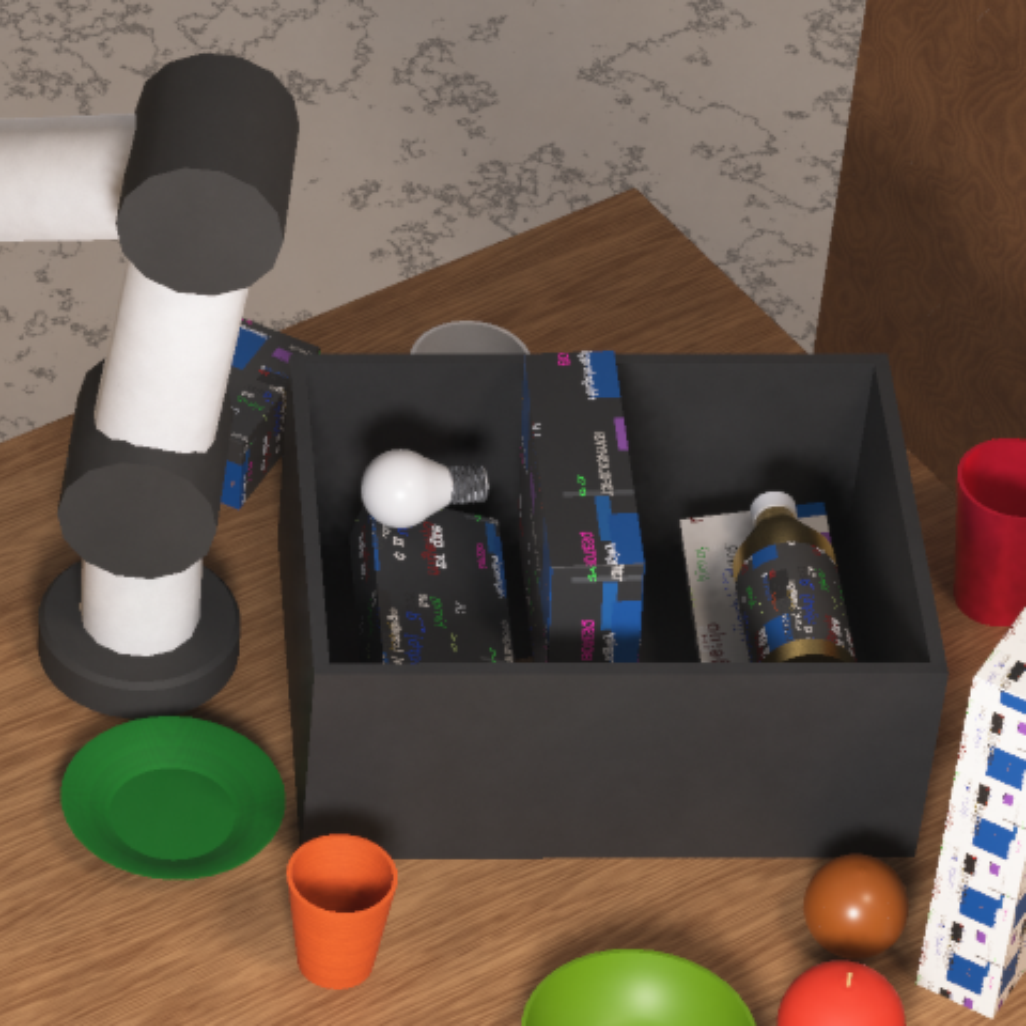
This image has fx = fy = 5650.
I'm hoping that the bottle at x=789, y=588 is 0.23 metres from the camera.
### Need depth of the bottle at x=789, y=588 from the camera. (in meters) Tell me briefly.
Depth: 3.63 metres.

